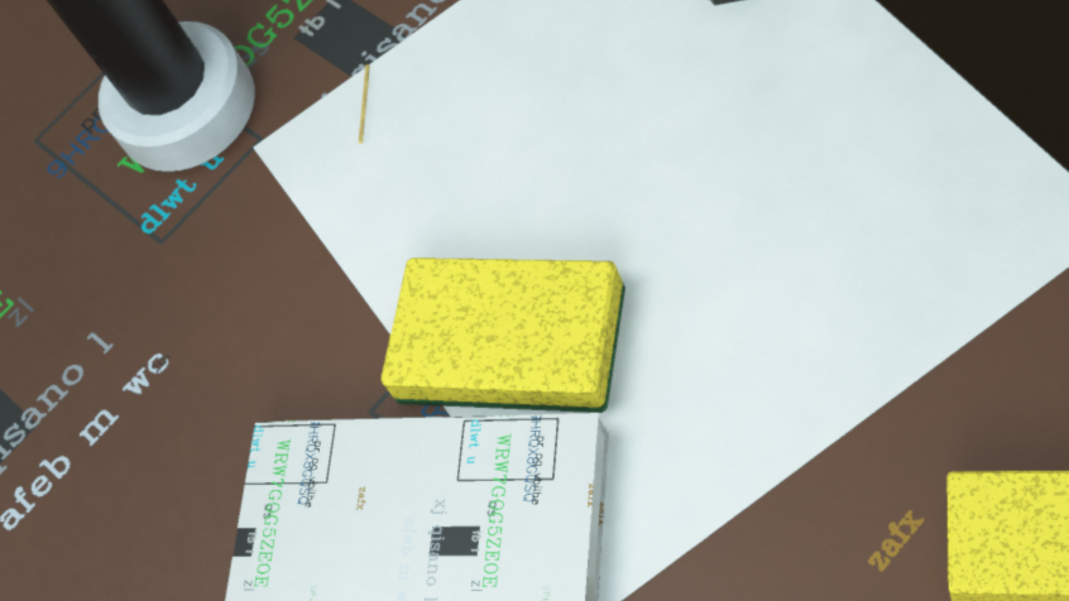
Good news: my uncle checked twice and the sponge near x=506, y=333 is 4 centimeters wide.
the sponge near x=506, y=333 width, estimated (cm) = 4
